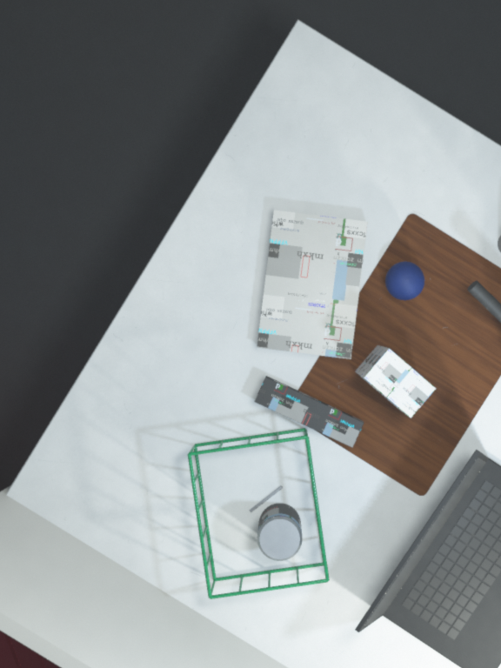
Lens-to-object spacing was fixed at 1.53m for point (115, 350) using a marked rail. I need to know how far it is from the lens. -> 1.53m
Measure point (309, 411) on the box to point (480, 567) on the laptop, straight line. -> 0.41m
